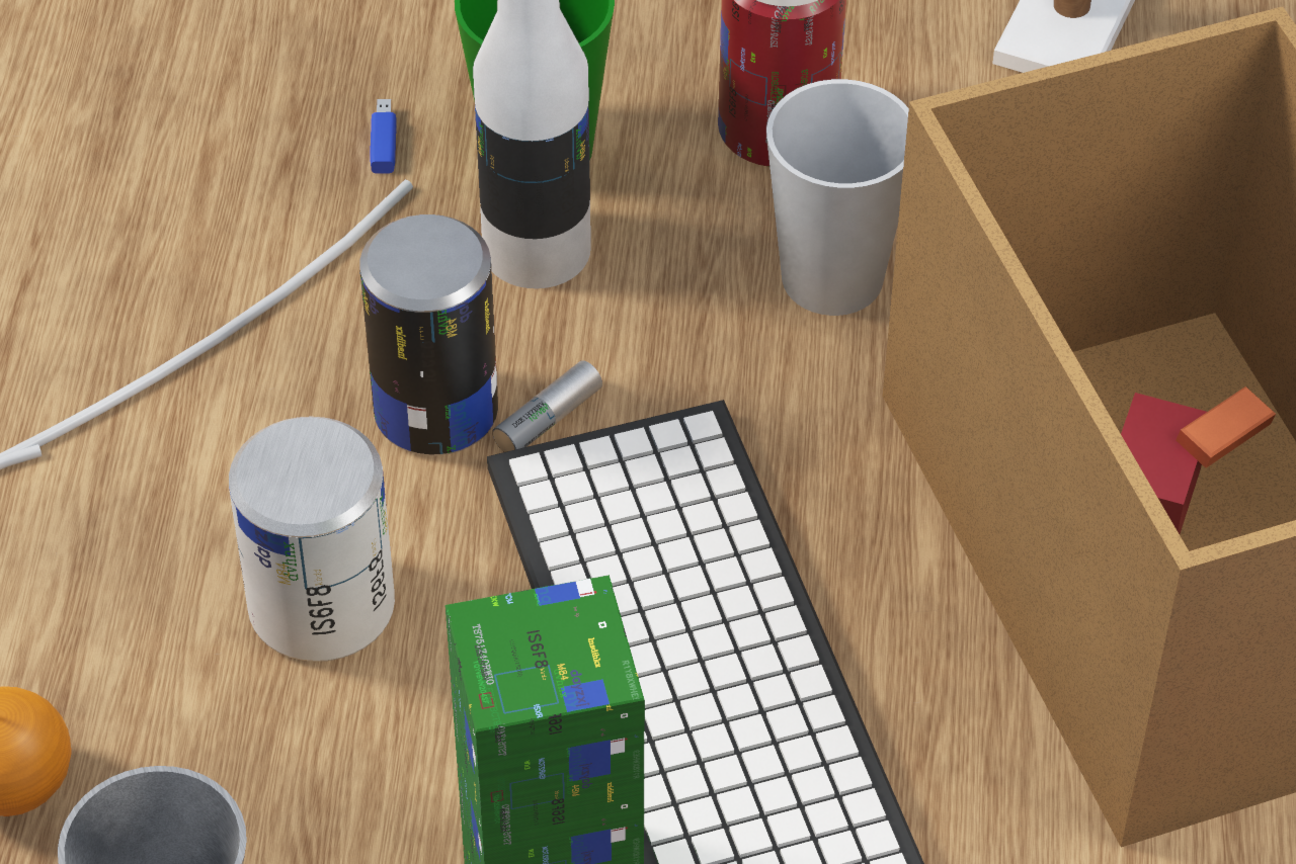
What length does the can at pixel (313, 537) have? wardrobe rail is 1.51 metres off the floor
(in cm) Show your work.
Depth ≈ 159.9 cm
Edges: (298, 417), (328, 660)
Apparent span = √((328 − 298)² + (660 − 417)²) = 245 px
Focal length ≈ 3260 px
Physical span = depth × apparent span ÷ focal length = 159.9 × 245 ÷ 3260 = 12.0 cm
